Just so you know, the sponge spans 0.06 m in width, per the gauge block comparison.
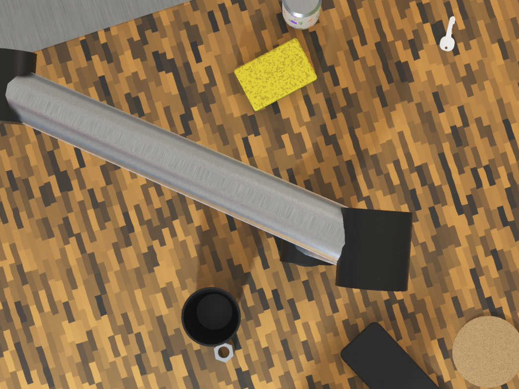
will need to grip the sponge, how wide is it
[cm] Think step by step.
True span ≈ 6.0 cm (given)
Answer: 6.0 cm
